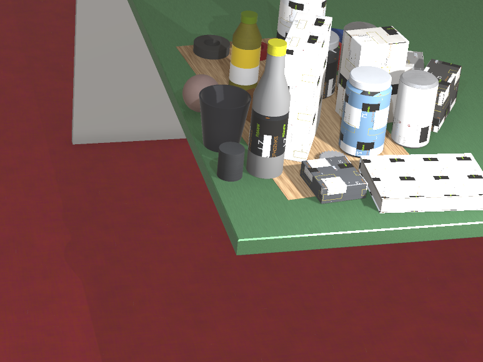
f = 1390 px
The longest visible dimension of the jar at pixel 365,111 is 0.15 m.
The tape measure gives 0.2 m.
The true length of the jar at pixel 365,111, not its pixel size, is 0.2 m.
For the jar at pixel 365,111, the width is 0.1 m.
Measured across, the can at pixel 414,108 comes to 0.08 m.
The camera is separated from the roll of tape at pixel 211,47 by 3.4 m.
